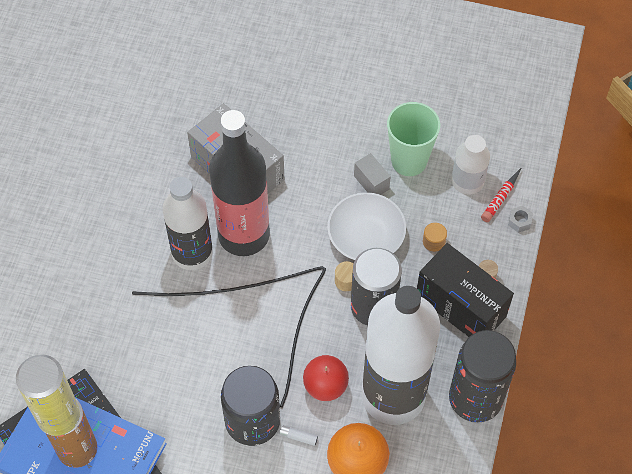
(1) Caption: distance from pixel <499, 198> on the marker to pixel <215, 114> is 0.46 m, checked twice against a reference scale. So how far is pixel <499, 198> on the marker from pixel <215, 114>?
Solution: 0.46 m
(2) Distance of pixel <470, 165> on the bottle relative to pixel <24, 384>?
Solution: 0.77 m
